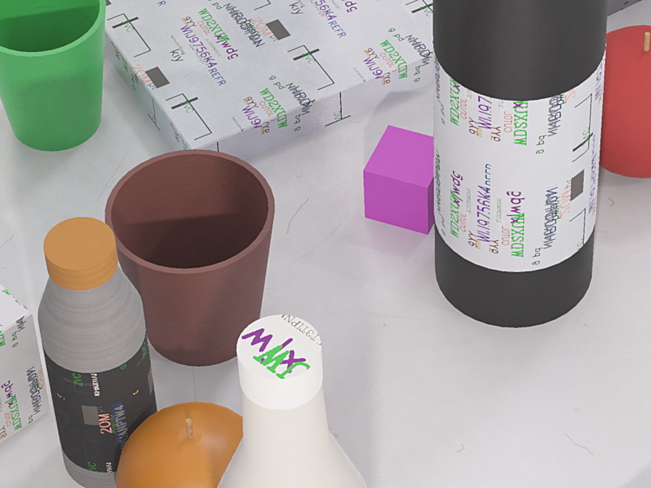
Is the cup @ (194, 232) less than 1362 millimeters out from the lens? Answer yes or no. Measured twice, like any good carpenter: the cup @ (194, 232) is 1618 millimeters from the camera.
no
